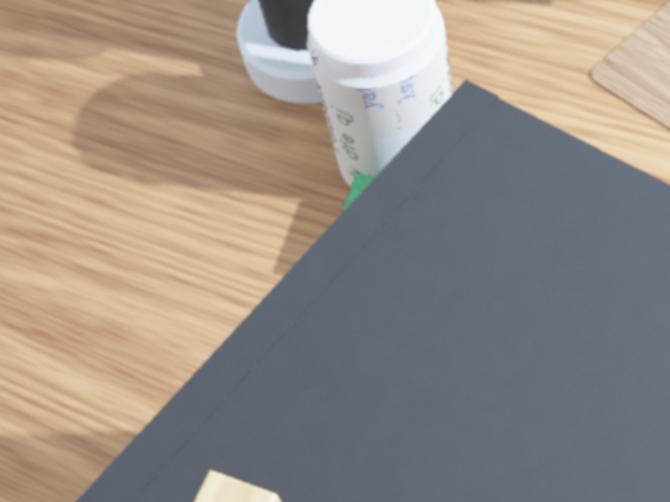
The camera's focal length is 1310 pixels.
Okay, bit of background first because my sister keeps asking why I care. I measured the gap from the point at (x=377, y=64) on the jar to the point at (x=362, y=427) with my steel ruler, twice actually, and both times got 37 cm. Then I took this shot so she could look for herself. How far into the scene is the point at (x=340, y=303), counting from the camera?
49.8 cm
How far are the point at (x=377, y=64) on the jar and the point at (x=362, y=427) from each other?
37 cm
